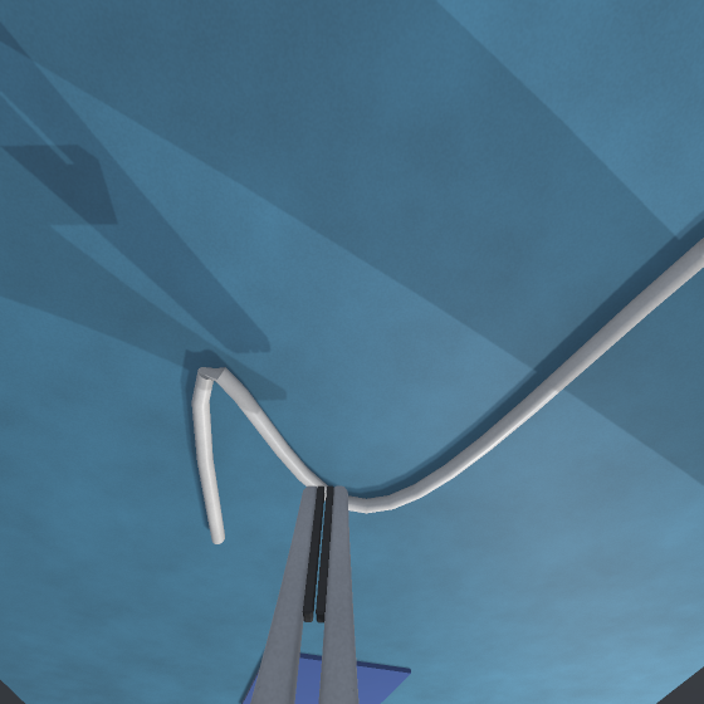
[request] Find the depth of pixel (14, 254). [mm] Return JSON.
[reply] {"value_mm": 112}
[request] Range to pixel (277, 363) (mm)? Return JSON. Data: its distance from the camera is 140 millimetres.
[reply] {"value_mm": 140}
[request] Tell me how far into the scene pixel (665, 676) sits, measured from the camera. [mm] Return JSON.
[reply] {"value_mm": 292}
